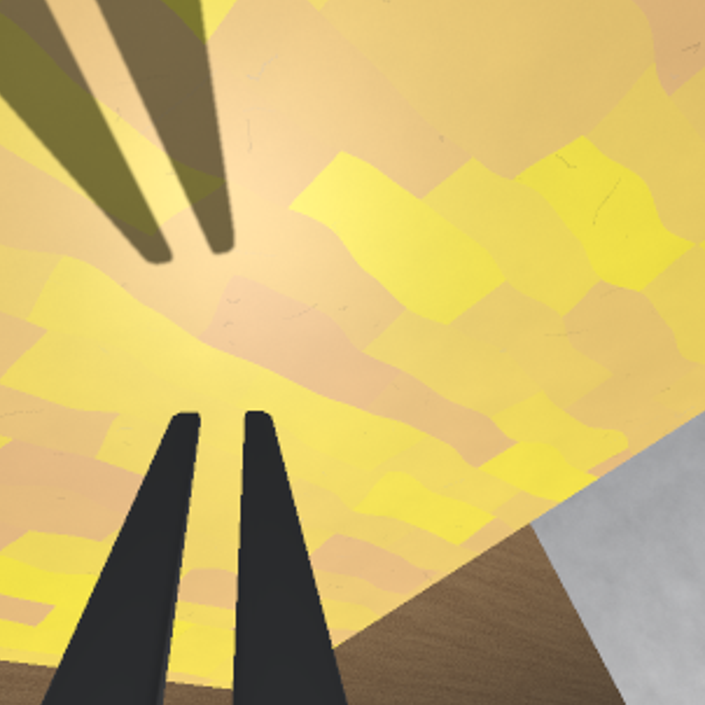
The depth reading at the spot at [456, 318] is 189 millimetres.
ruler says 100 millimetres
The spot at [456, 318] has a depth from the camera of 100 millimetres.
